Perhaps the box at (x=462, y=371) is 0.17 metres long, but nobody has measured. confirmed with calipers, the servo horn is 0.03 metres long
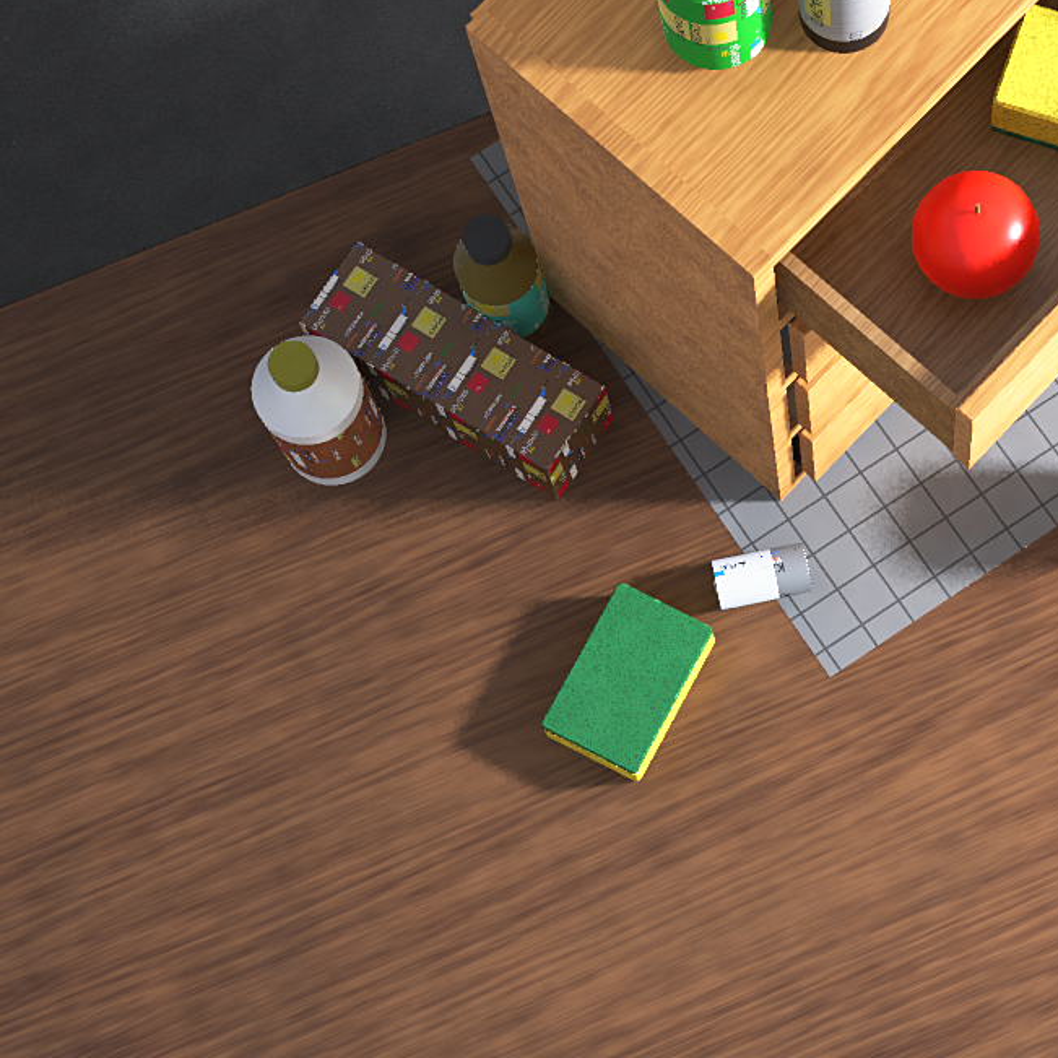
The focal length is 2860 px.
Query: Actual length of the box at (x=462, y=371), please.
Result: 0.21 metres
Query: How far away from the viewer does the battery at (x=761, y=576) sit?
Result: 1.86 metres
